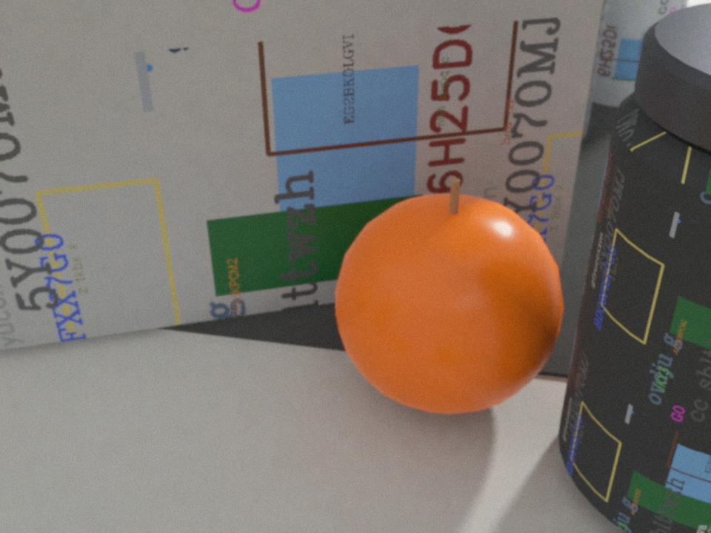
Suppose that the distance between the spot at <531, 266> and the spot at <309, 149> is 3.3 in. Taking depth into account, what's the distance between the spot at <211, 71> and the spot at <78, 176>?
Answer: about 2.1 in
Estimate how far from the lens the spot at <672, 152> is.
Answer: about 6.6 in
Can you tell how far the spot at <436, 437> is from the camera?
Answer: about 9.9 in
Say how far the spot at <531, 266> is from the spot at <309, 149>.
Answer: 3.3 in
